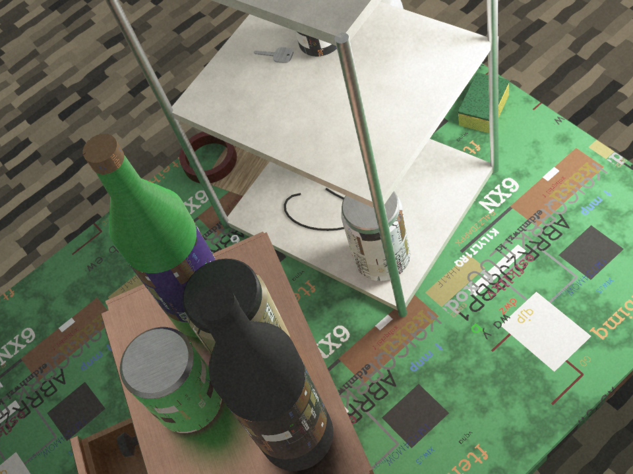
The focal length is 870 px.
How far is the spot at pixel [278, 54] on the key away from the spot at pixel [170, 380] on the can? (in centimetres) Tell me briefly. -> Around 56 centimeters.
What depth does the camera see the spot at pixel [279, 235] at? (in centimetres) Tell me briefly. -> The depth is 141 centimeters.
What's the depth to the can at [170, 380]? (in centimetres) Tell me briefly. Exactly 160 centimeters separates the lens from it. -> The answer is 160 centimeters.
